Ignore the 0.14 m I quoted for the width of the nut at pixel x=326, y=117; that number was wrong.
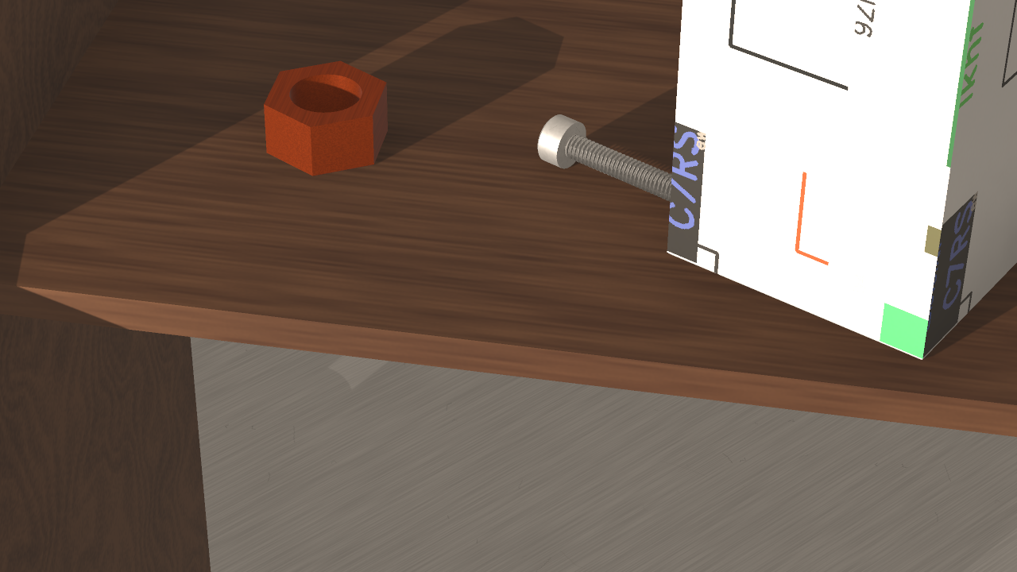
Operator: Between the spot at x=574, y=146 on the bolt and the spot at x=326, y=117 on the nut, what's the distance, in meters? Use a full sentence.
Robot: Between the spot at x=574, y=146 on the bolt and the spot at x=326, y=117 on the nut, the distance is 0.057 m.
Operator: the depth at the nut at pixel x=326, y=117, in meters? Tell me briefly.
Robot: The depth of the nut at pixel x=326, y=117 is 0.54 m.
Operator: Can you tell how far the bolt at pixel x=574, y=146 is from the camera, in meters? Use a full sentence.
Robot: Relative to the camera, the bolt at pixel x=574, y=146 sits at a depth of 0.543 m.
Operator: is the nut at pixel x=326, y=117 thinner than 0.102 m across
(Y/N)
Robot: Y
